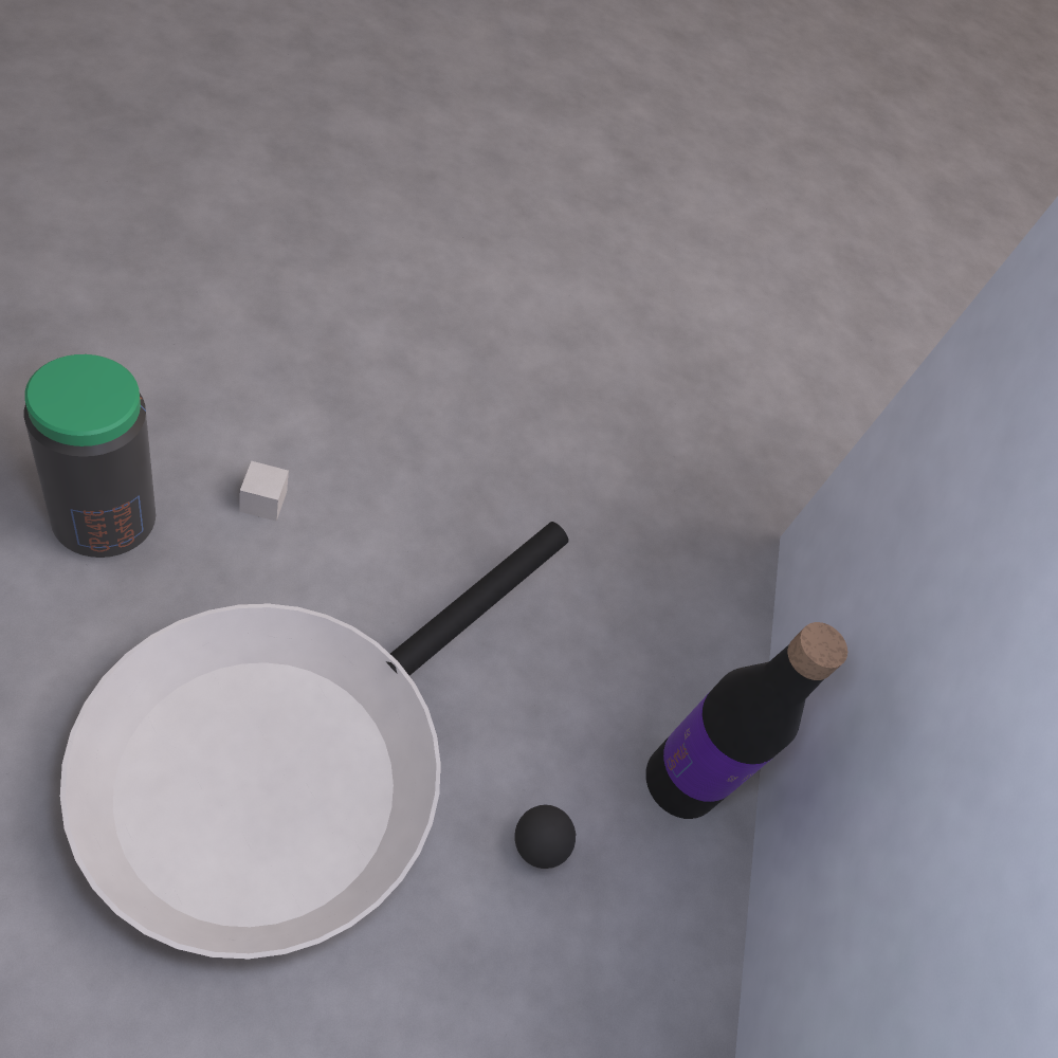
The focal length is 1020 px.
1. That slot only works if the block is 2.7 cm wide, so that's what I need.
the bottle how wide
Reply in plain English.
The bottle has a width of 5.8 cm.
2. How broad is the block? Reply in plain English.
Measured across, the block comes to 3.3 cm.
